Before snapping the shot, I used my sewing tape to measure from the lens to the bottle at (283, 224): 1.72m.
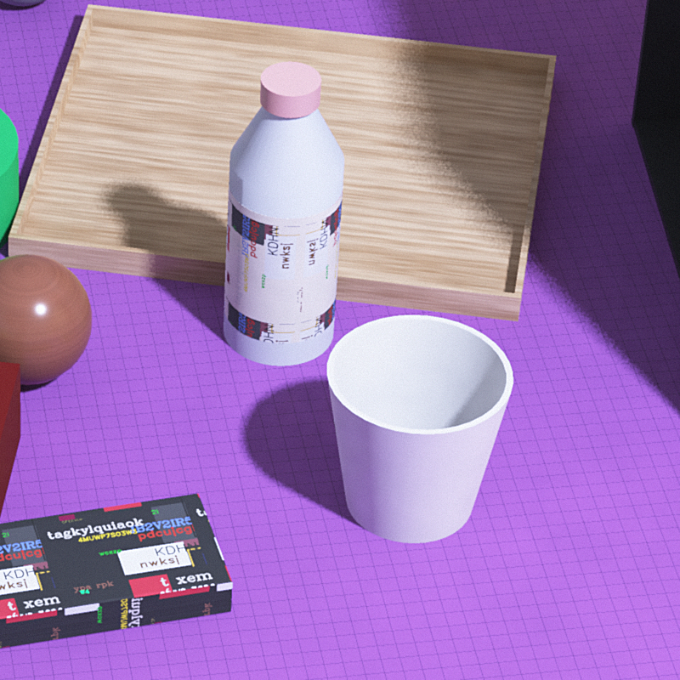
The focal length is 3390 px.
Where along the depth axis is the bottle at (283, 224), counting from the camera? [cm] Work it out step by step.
Distance ≈ 172.0 cm (as stated)
So the depth is 172.0 cm.
